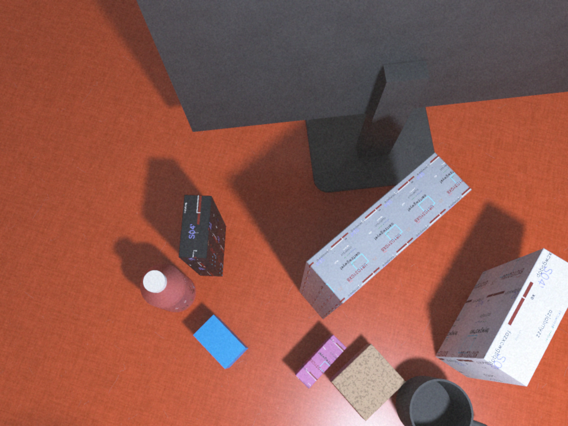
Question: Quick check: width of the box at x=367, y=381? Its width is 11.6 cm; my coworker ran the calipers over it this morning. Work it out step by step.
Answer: Actual size ≈ 11.6 cm (from the question)
There's nothing to calculate: the width is 11.6 cm.
